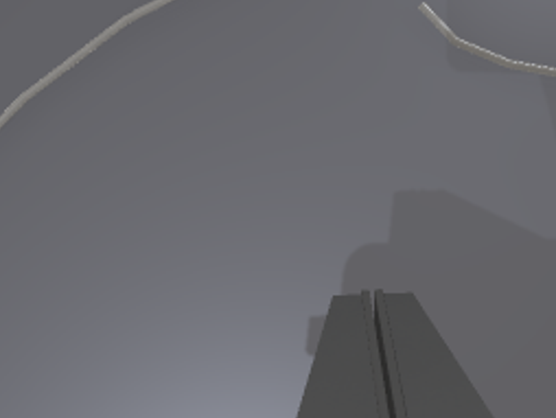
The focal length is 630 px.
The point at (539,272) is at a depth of 20 cm.
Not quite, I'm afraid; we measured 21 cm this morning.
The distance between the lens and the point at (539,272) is 21 cm.
